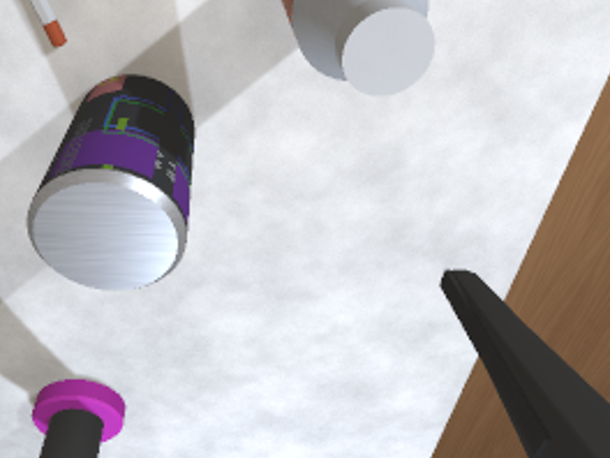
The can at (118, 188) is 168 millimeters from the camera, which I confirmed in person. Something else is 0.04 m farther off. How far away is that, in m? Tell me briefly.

Going by the figure you gave, it's 0.208 m.

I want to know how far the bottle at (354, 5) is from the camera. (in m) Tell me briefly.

The camera depth at the bottle at (354, 5) is 0.143 m.

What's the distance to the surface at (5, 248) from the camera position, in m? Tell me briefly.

The depth of the surface at (5, 248) is 0.293 m.

